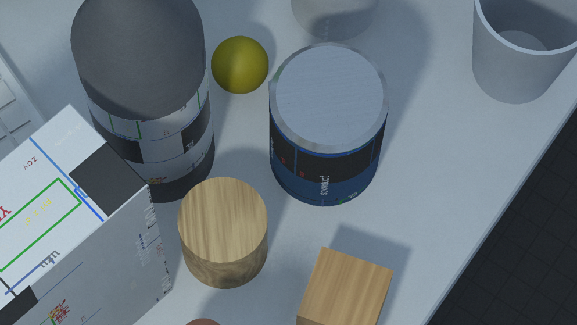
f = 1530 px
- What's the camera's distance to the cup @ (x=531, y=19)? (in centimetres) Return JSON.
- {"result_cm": 105.9}
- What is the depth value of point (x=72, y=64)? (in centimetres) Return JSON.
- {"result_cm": 106.7}
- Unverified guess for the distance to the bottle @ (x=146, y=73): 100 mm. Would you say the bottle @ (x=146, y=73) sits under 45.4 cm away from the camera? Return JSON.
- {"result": false}
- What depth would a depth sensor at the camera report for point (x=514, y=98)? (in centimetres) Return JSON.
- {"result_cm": 104.7}
